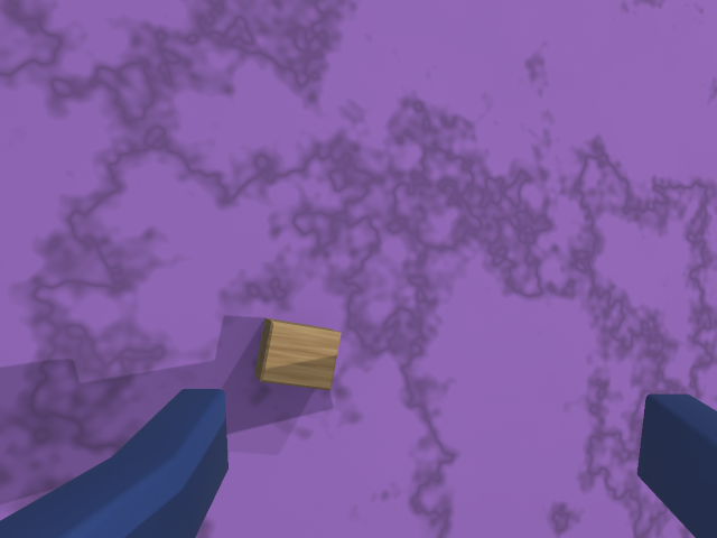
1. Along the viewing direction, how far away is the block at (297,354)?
13.3 centimeters or so.
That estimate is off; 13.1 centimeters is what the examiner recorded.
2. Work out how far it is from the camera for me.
Depth: 13.1 centimeters.
